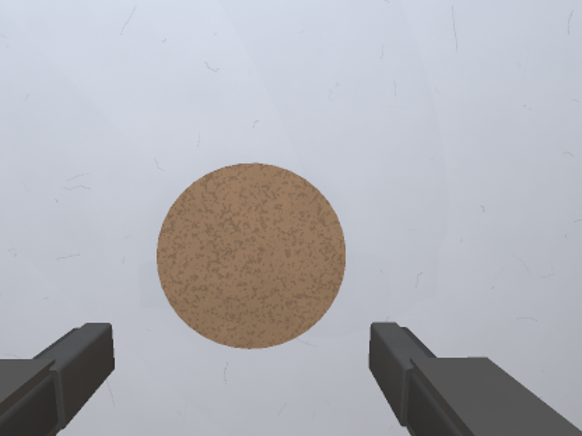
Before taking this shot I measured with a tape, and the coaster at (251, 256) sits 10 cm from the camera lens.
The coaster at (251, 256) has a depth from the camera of 10 cm.
